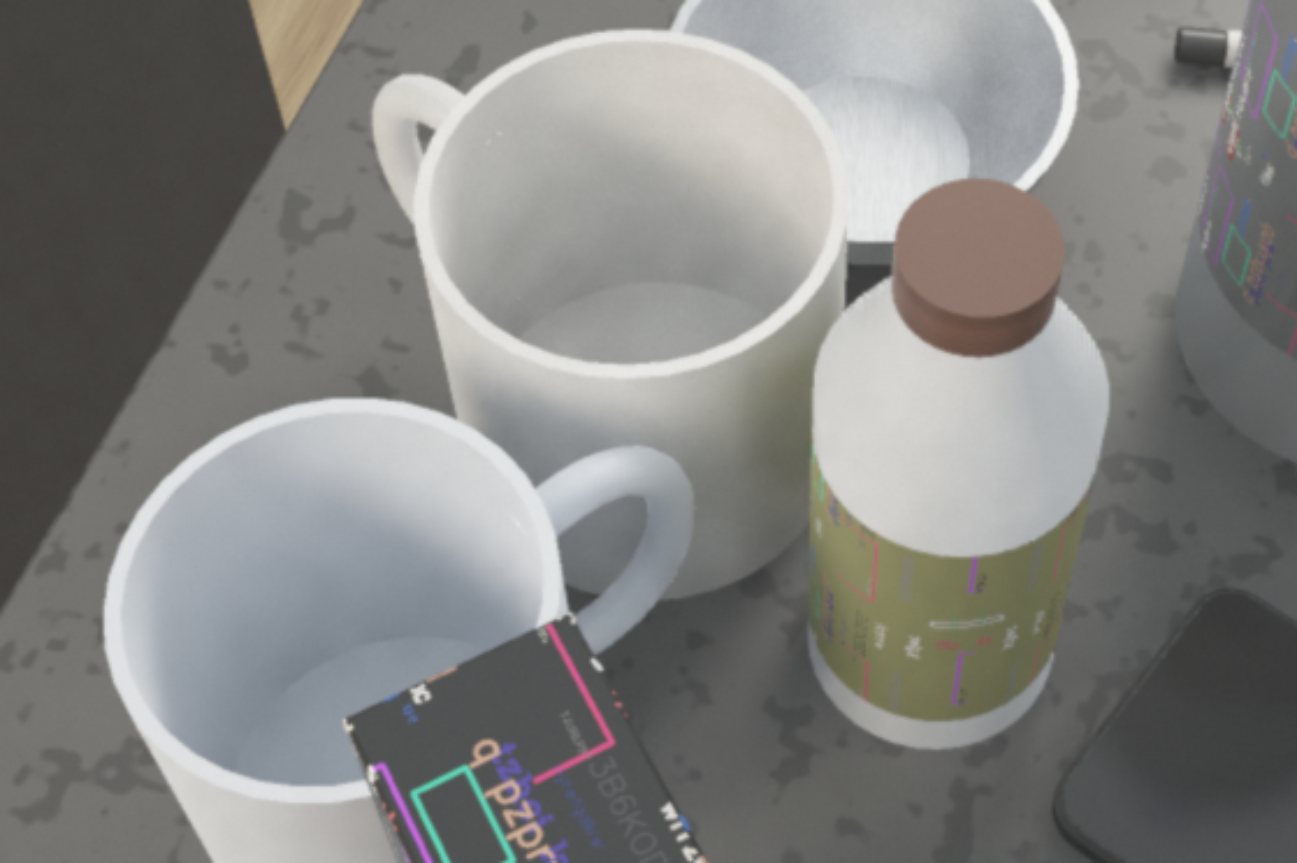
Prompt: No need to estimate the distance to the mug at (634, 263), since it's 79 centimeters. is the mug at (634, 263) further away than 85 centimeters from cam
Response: No

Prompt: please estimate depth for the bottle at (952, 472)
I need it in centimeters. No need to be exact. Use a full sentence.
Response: Seen from the camera, the bottle at (952, 472) lies at a depth of 59 centimeters.

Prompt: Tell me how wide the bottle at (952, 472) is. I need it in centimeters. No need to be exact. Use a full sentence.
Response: Edge to edge, the bottle at (952, 472) spans 7 centimeters.

